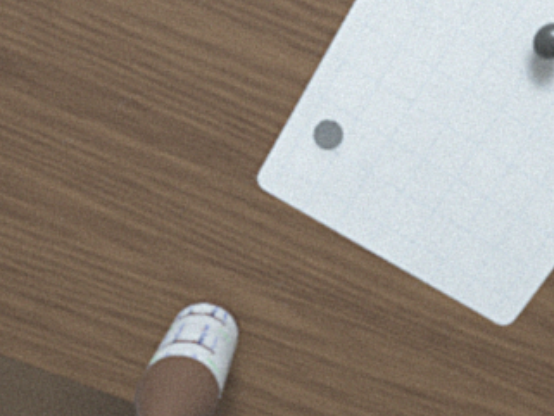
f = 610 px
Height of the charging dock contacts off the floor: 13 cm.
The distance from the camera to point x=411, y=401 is 54 cm.
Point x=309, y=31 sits 48 cm from the camera.
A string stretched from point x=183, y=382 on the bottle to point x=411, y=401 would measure 24 cm.
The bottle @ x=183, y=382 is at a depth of 40 cm.
